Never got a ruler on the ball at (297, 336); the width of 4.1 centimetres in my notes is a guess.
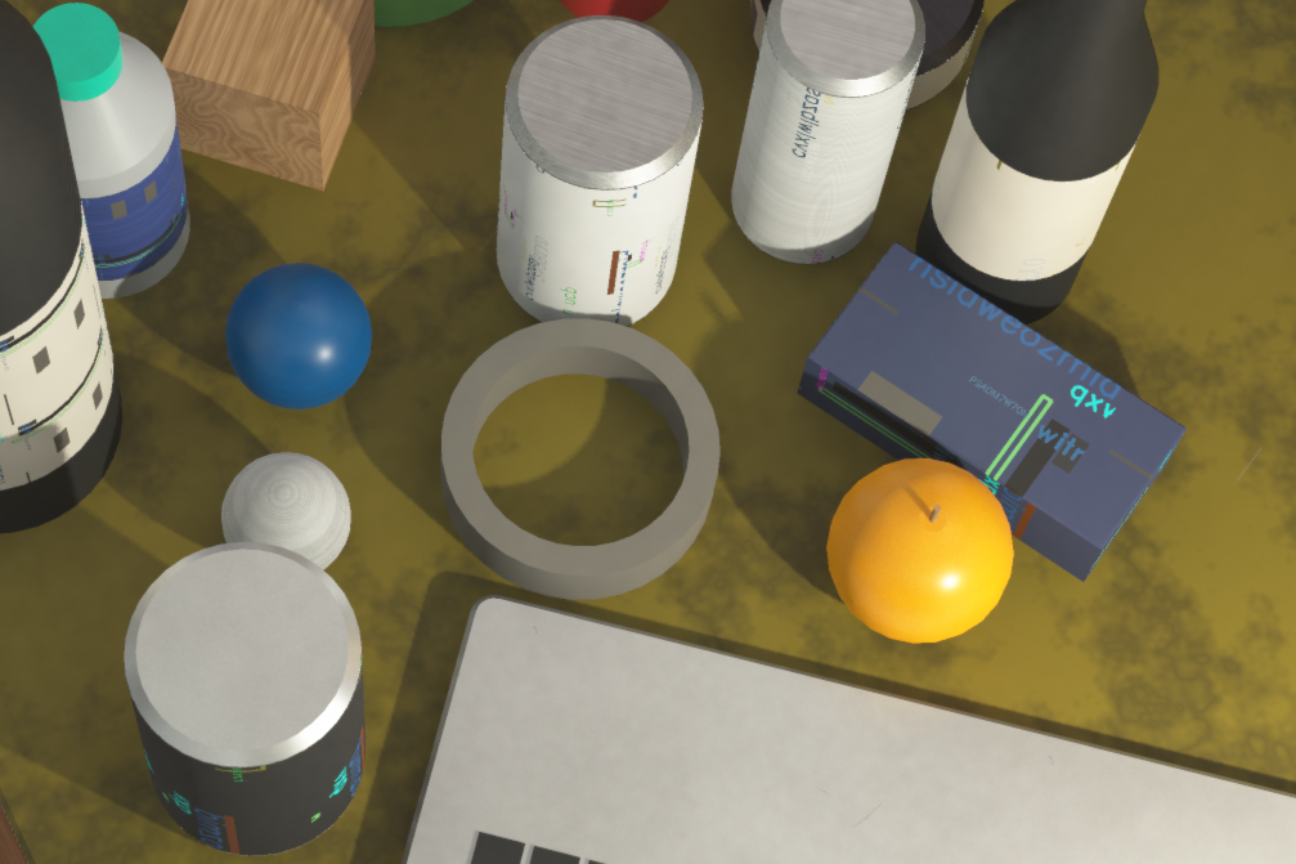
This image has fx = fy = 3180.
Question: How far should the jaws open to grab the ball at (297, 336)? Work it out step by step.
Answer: Distance from the camera ≈ 110.9 cm
Edge pixels: (225, 336), (371, 336)
Size in pixels = 371 − 225 = 146 px
Real size = distance from the camera × size in pixels / focal length = 110.9 × 146 / 3180 = 5.1 cm
